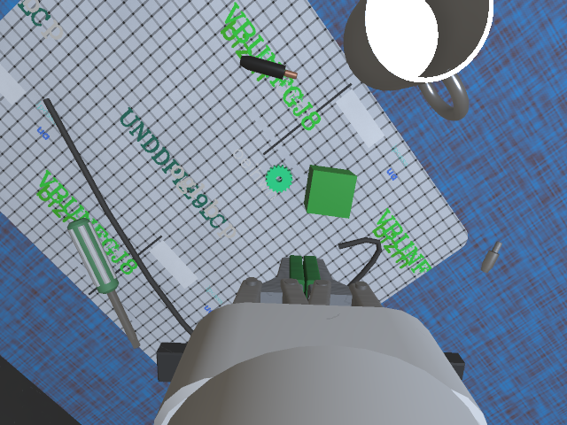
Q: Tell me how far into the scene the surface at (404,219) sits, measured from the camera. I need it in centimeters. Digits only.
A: 34.9
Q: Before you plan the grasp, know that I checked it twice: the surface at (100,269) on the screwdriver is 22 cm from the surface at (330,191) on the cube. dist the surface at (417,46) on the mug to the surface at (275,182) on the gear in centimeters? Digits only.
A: 16.5
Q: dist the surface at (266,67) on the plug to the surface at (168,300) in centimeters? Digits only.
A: 23.7
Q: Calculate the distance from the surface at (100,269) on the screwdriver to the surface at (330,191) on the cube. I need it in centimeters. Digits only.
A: 22
